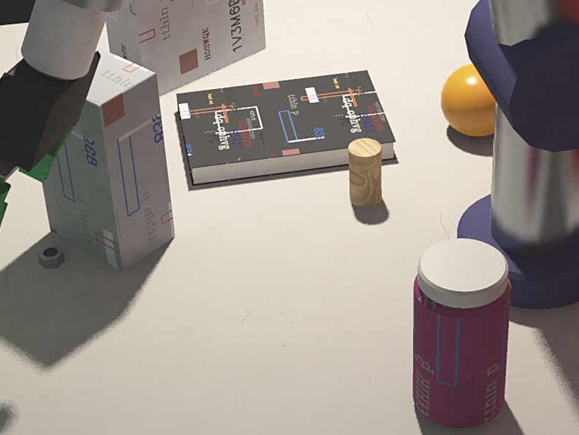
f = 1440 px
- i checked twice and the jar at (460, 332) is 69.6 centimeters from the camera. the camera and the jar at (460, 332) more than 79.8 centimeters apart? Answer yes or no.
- no
